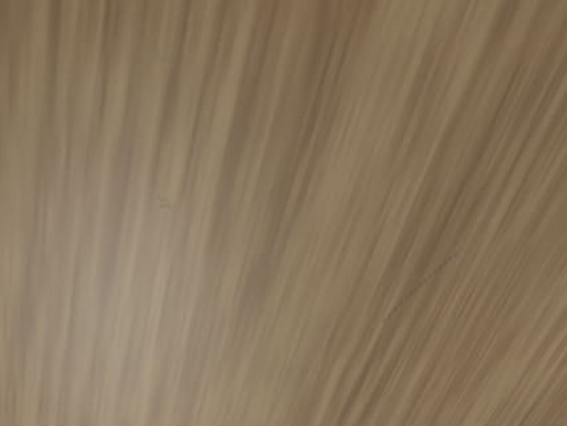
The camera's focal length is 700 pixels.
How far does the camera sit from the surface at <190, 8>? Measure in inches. Around 3.7 inches.
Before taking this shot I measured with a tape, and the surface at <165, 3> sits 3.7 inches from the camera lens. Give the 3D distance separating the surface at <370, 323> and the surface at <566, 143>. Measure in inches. Around 2 inches.
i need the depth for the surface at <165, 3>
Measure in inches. 3.7 inches.
